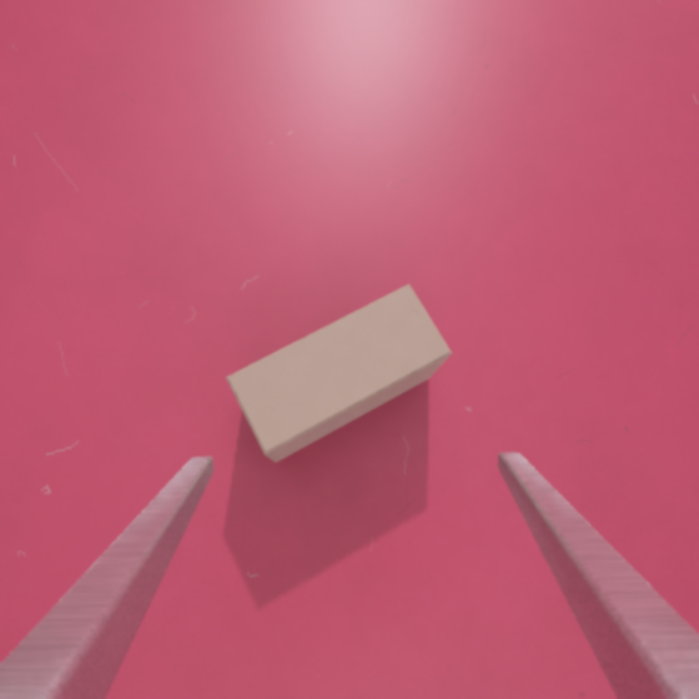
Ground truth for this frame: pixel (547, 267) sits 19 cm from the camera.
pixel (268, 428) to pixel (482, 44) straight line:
18 cm
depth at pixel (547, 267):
19 cm
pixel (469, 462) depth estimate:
17 cm
